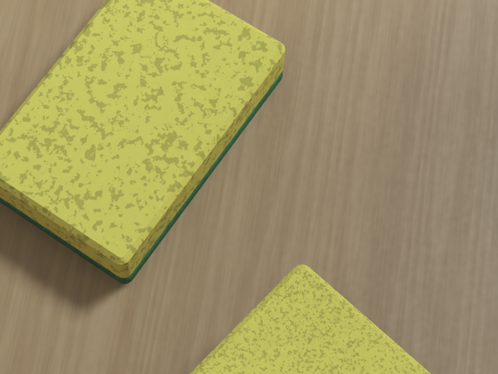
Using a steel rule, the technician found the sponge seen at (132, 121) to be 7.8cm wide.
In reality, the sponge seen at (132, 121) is 7.8cm wide.
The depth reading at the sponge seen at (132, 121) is 56.7cm.
